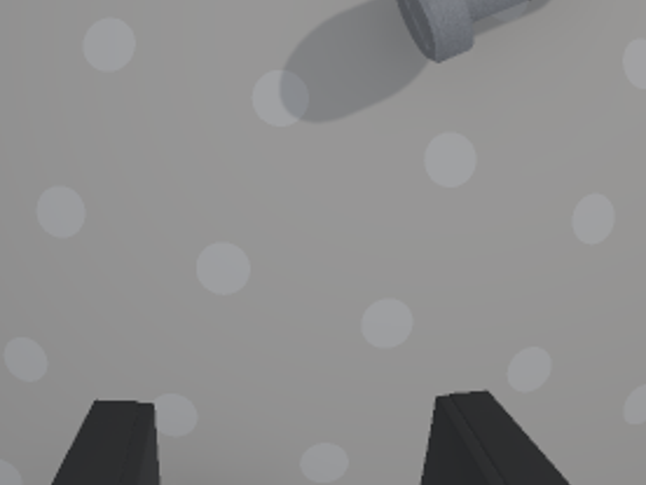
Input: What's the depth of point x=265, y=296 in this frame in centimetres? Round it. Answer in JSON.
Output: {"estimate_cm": 15}
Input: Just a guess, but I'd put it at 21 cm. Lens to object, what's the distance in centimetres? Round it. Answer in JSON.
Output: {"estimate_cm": 15}
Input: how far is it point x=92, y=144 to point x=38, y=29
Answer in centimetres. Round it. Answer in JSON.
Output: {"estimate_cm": 3}
